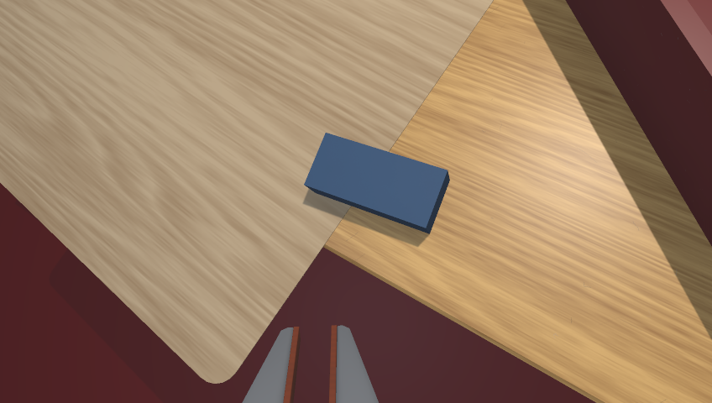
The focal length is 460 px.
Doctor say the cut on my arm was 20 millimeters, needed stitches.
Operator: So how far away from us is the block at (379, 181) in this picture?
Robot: About 231 millimeters from the camera.
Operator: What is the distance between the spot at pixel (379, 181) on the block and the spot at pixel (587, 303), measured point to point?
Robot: Approximately 113 millimeters.
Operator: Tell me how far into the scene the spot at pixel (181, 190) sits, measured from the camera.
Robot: About 282 millimeters.
